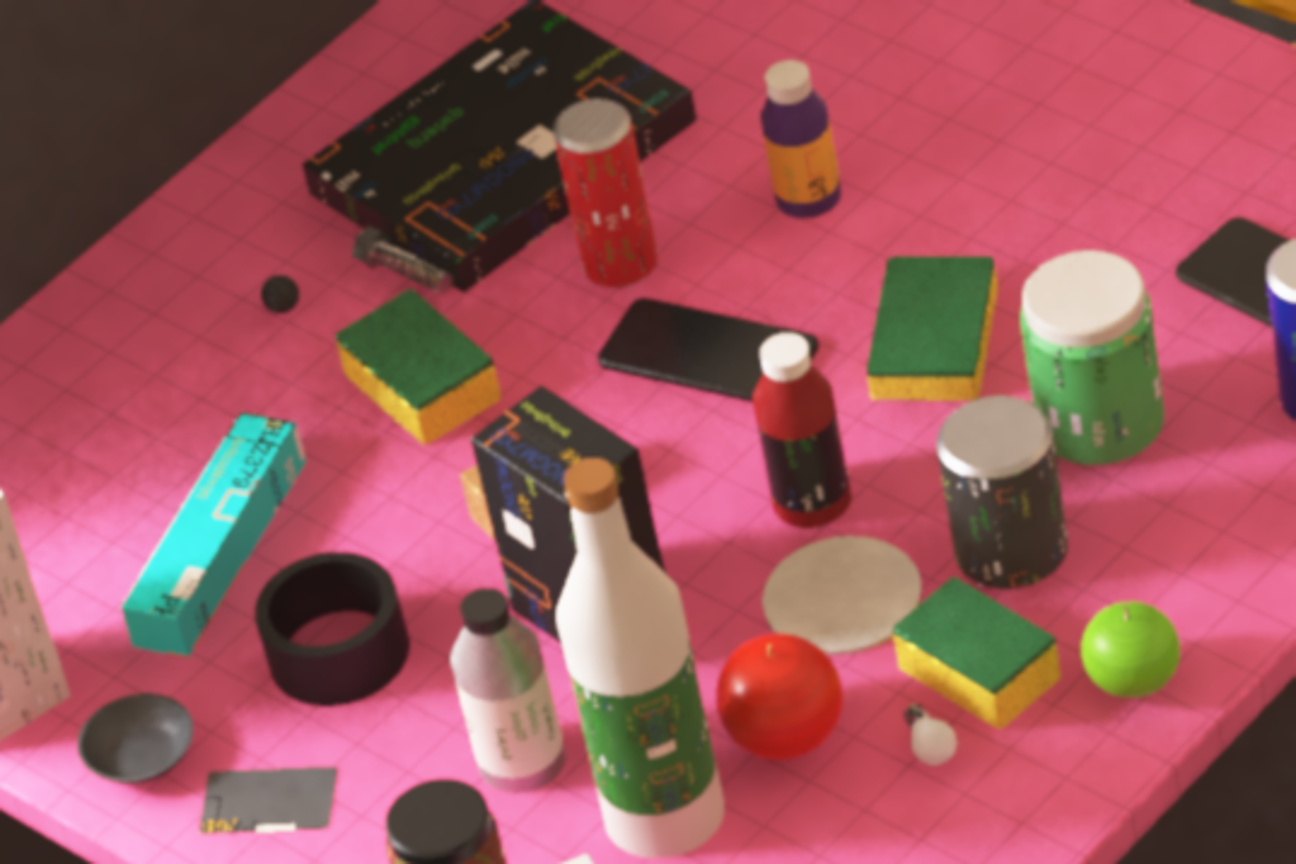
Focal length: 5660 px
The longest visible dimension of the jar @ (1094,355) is 0.14 meters.
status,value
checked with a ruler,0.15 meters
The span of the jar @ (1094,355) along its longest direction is 0.15 meters.
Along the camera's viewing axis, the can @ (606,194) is 4.12 meters out.
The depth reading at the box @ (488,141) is 4.29 meters.
